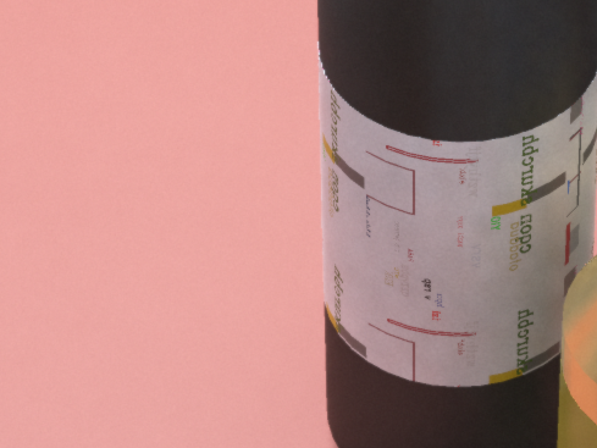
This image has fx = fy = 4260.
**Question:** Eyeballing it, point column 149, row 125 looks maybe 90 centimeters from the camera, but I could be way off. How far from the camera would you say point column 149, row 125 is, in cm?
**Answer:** 104.7 cm

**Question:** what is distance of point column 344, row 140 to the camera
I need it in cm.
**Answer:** 89.5 cm

